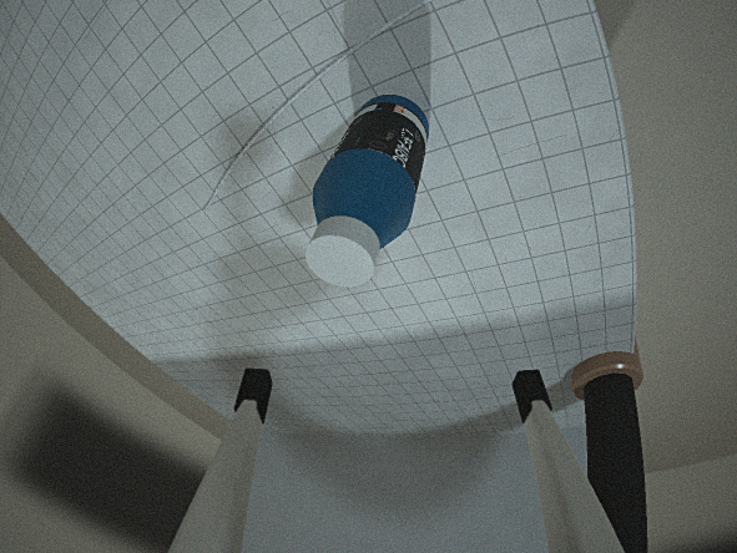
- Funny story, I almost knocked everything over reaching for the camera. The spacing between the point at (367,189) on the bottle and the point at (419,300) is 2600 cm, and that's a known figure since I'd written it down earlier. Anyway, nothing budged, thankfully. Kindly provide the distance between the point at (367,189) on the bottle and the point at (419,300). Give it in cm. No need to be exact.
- That 2600 cm doesn't fit this picture. I'd estimate 22 cm.
